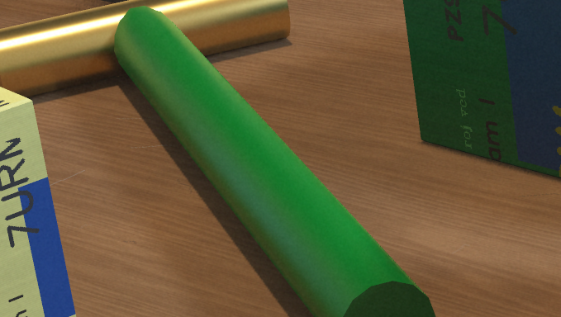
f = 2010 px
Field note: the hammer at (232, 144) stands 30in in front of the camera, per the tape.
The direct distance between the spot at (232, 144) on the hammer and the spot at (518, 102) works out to 4.3in.
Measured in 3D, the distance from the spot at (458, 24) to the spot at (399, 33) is 7.1in.
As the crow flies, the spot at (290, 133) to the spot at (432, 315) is 9.2in.
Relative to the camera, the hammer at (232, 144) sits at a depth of 30in.
